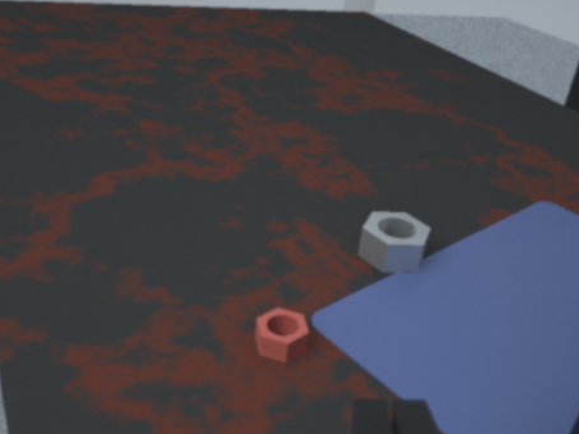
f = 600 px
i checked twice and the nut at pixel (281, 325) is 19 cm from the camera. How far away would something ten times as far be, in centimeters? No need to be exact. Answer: 190 cm.
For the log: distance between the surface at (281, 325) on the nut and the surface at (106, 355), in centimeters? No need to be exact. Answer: 5 cm.
